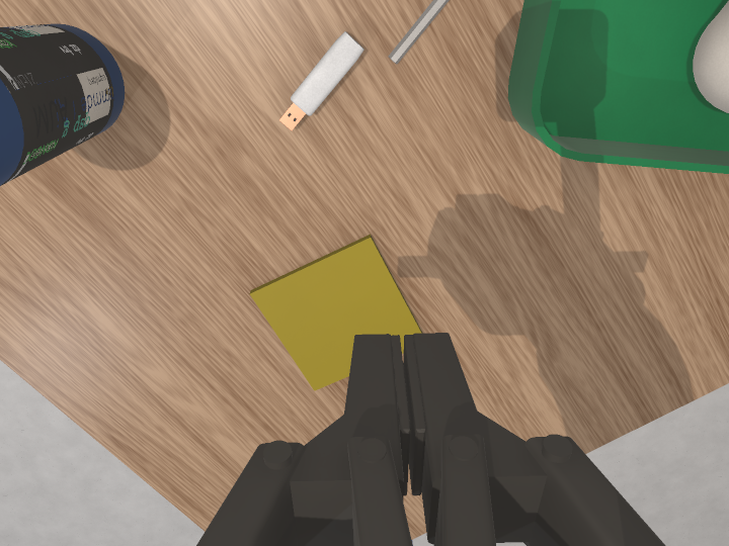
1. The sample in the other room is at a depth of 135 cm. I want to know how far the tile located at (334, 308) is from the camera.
33.6 cm
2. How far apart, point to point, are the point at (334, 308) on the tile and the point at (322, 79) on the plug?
13.1 cm
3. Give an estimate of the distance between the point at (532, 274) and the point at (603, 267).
4.3 cm
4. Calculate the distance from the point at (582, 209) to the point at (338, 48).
16.1 cm
